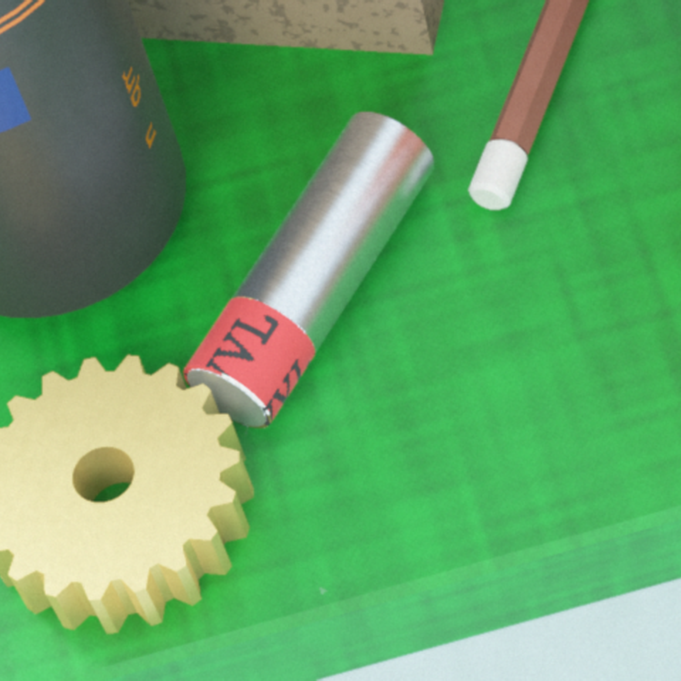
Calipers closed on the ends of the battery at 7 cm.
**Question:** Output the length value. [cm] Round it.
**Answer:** 7 cm

